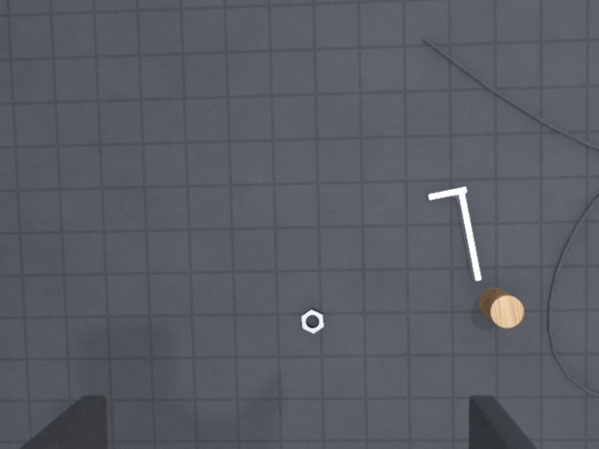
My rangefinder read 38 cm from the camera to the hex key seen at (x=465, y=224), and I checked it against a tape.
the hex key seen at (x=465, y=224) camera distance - 38 cm.
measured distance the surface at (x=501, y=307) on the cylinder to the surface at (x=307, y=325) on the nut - 13.6 cm.
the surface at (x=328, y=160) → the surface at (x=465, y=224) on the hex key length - 10.8 cm.
